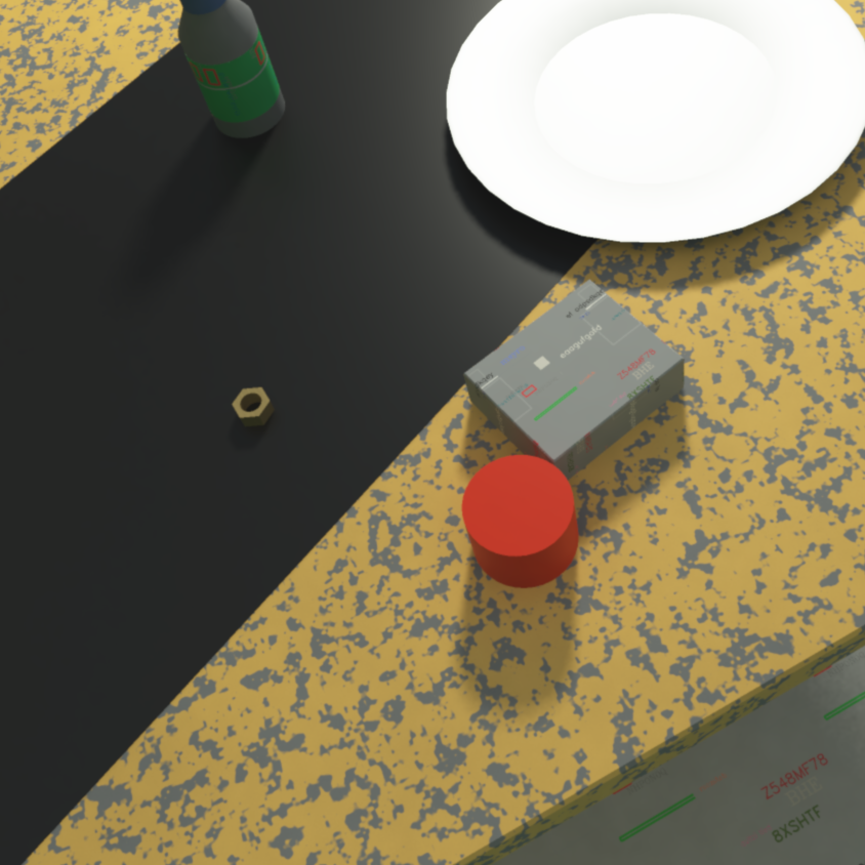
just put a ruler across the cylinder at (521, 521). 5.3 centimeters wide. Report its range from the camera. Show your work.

Physical size: about 5.3 cm, as given
Opposite edges: (468, 534), (574, 508)
Size in pixels = sqrt((574 - 468)^2 + (534 - 508)^2) = 109 px
Focal length: about 1170 px
Depth = focal length * physical size / size in pixels = 1170 * 5.3 / 109 = 56.9 cm
